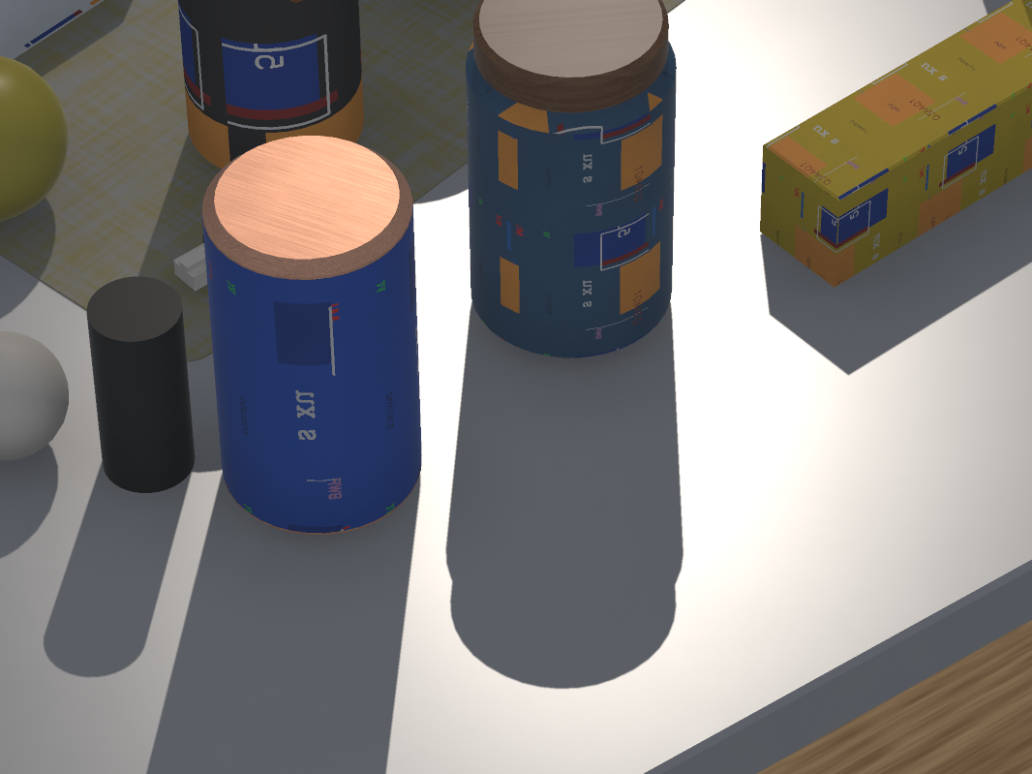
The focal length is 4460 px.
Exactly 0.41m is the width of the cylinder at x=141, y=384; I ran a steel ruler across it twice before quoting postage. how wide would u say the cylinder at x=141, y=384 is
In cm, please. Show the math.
0.41m can't be right, so I'll go by the picture.
Distance: about 144.8 cm
Edge pixels: (95, 389), (188, 379)
Size in pixels = sqrt((188 - 95)^2 + (389 - 379)^2) = 94 px
Actual size = distance * size in pixels / focal length = 144.8 * 94 / 4460 = 3.1 cm
